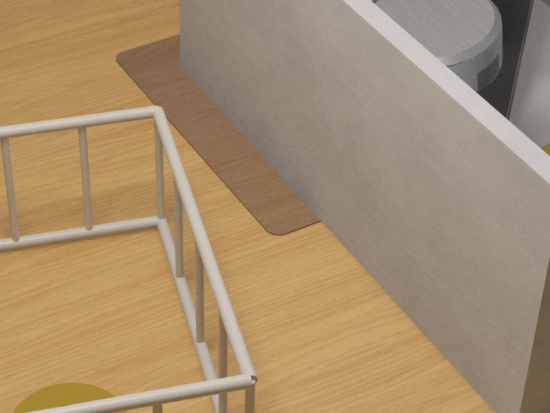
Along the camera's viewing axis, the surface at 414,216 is 0.83 metres out.
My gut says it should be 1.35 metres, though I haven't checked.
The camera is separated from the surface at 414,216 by 0.83 metres.
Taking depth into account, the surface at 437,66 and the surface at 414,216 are 0.1 metres apart.
